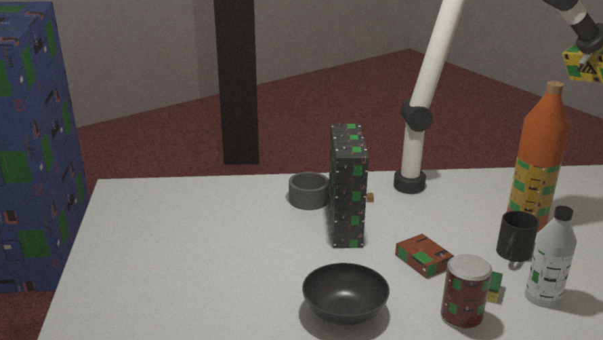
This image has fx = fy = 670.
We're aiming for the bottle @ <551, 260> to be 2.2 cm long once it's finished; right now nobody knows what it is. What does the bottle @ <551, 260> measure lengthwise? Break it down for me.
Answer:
Depth ≈ 116.6 cm
Edge pixels: (540, 306), (565, 206)
Size in pixels = √((565 − 540)² + (306 − 206)²) = 103 px
Real size = depth × size in pixels ÷ focal length = 116.6 × 103 ÷ 670 = 17.9 cm
